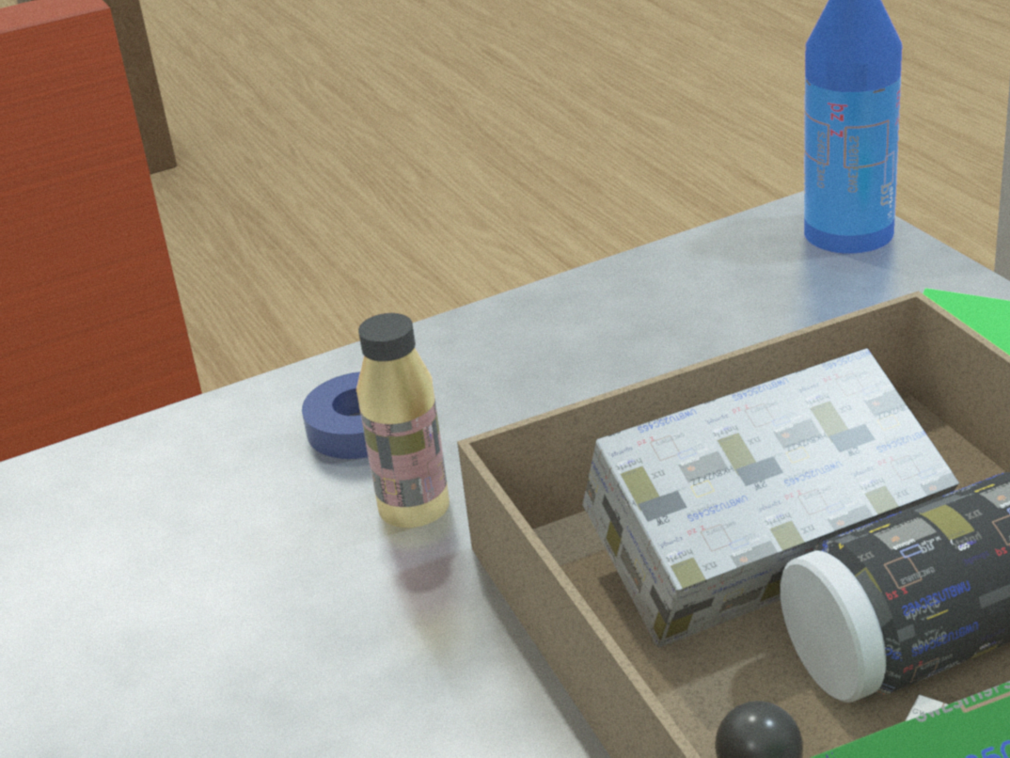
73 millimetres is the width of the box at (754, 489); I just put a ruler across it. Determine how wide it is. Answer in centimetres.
7.3
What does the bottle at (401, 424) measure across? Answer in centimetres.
3.2
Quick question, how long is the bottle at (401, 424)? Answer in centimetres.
9.9
